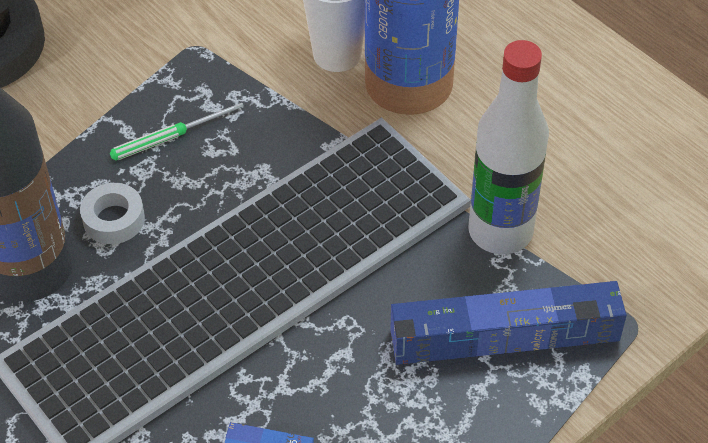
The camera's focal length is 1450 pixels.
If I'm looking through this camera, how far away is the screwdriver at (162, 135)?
The camera depth at the screwdriver at (162, 135) is 138.7 cm.
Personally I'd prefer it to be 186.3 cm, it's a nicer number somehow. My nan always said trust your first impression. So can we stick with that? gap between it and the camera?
Seen from the camera, the screwdriver at (162, 135) lies at a depth of 138.7 cm.
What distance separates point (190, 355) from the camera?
Seen from the camera, point (190, 355) lies at a depth of 123.2 cm.
